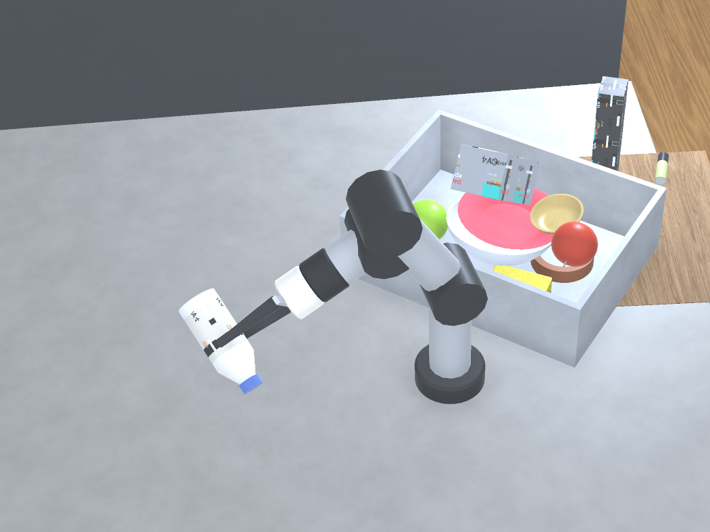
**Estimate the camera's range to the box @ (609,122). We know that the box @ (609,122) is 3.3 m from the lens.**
3.3 m

